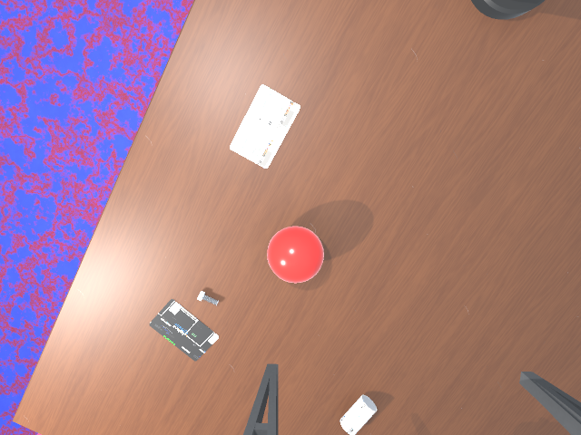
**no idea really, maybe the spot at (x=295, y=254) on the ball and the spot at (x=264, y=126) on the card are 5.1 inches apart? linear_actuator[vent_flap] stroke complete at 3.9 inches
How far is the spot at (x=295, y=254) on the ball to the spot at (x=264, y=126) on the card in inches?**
Taking depth into account, the spot at (x=295, y=254) on the ball and the spot at (x=264, y=126) on the card are 6.3 inches apart.

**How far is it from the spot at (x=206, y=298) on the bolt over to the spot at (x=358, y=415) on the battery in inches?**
Straight-line distance, the spot at (x=206, y=298) on the bolt to the spot at (x=358, y=415) on the battery: 10.4 inches.

